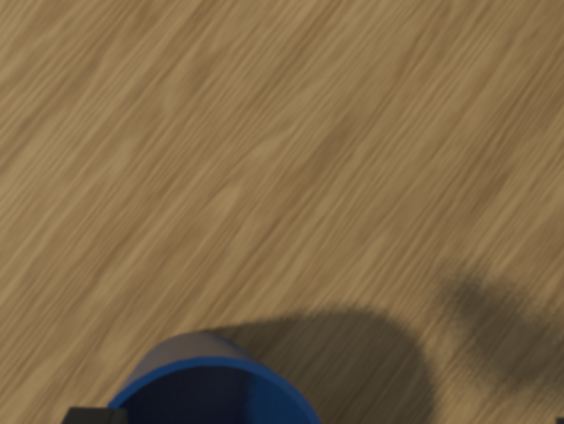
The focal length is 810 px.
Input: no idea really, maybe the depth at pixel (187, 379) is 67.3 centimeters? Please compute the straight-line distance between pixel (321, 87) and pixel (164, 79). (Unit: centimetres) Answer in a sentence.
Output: The distance from pixel (321, 87) to pixel (164, 79) is 7 centimeters.
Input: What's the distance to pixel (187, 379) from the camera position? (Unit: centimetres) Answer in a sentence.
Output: Measured from the camera, pixel (187, 379) is 36.2 centimeters away.
